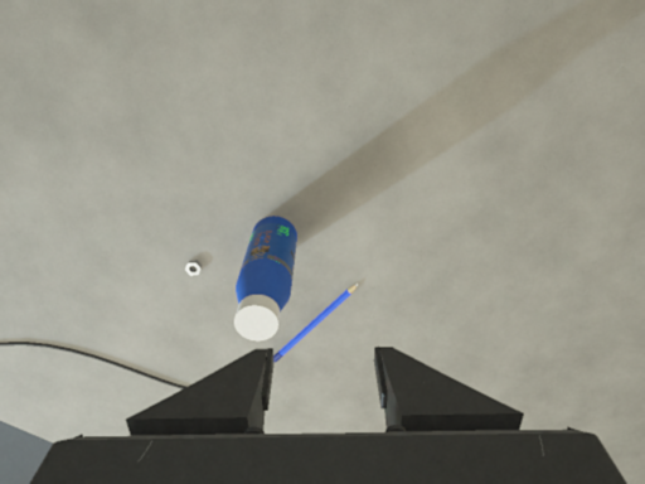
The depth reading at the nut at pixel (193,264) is 17 inches.
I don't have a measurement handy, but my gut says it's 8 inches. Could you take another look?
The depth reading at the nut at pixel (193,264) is 17 inches.
